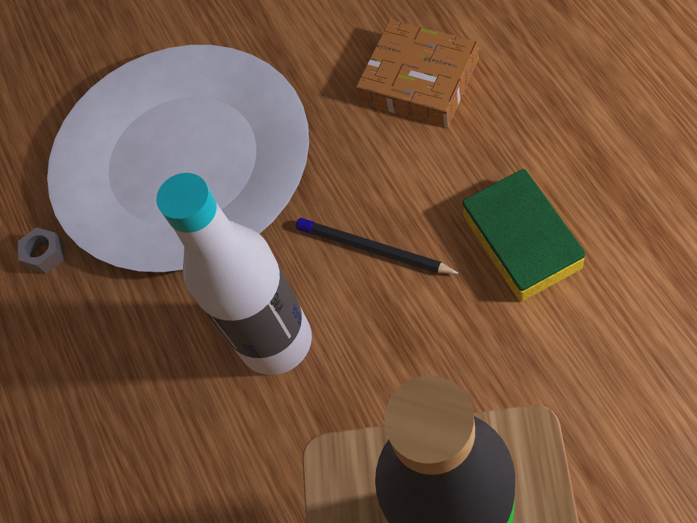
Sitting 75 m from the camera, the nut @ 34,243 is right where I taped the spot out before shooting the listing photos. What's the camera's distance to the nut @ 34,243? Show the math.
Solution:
75 m can't be right, so I'll go by the picture.
Real size ~ 3.6 cm
Edge pixels: (23, 264), (59, 237)
Size in pixels = sqrt((59 - 23)**2 + (264 - 237)**2) = 45 px
Focal length ~ 900 px
Distance = focal length * real size / size in pixels = 900 * 3.6 / 45 = 72.0 cm
